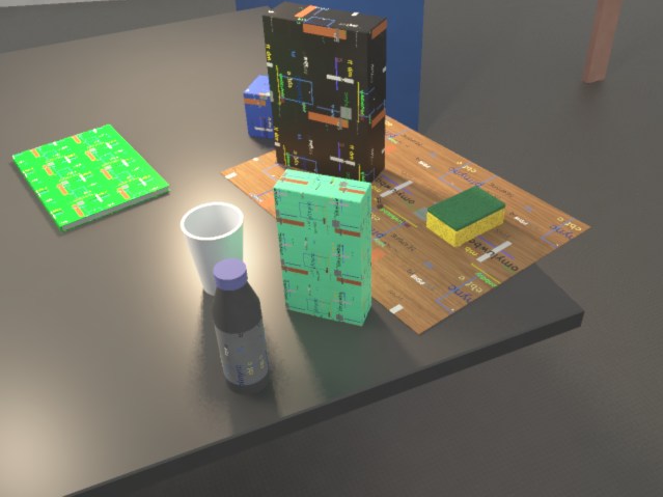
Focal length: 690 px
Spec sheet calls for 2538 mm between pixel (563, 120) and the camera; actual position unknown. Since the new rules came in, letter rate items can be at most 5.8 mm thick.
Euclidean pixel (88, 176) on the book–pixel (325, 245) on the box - 473 mm.
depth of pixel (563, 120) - 2508 mm.
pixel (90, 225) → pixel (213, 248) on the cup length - 266 mm.
